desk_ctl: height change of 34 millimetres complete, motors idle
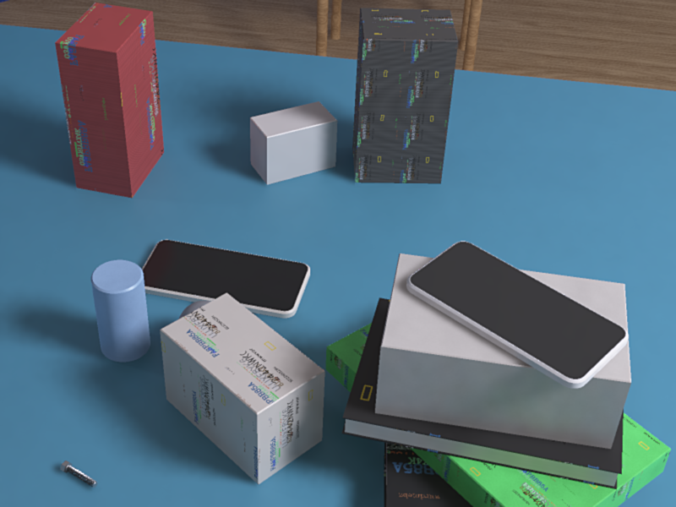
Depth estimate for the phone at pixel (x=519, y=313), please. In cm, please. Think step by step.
Actual size ≈ 14.8 cm
Edge pixels: (432, 260), (605, 364)
Size in the image = √((605 - 432)² + (364 - 260)²) = 202 px
Focal length ≈ 1050 px
Depth = focal length · actual size / size in the image = 1050 · 14.8 / 202 = 76.9 cm
